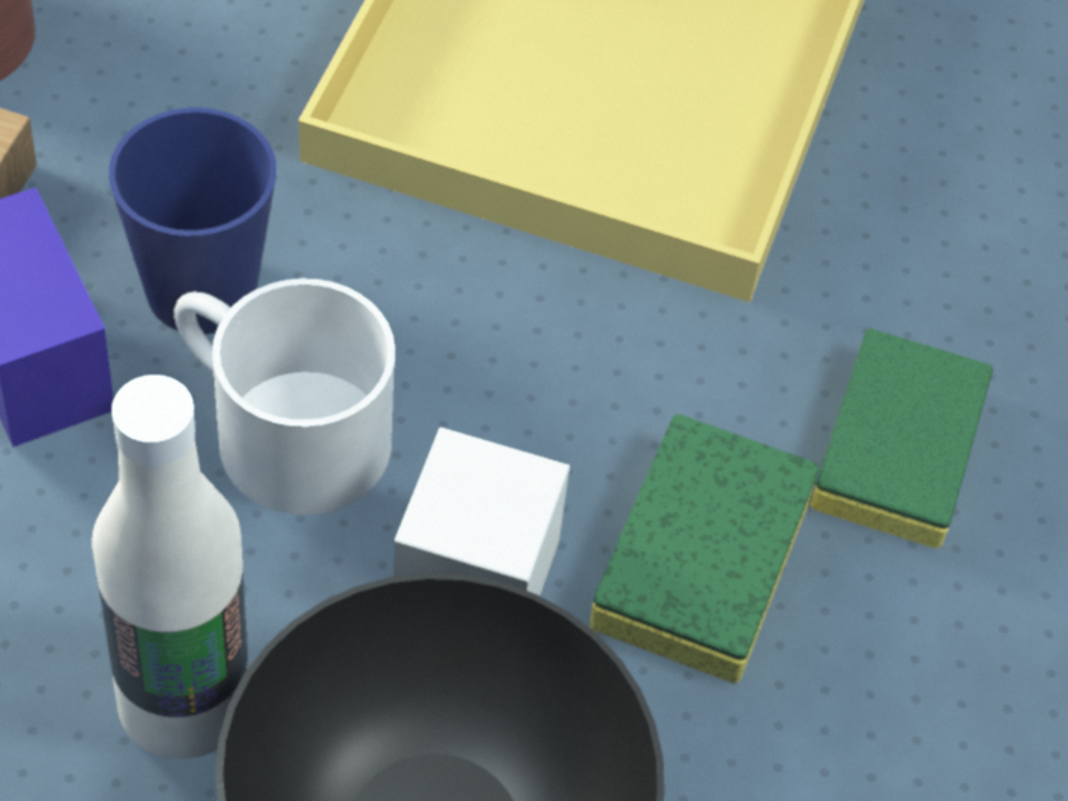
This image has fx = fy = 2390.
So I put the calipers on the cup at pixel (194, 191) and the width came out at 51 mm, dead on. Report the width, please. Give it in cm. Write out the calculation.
Physical size ≈ 5.1 cm (from the question)
No estimate is needed, so the answer is 5.1 cm.
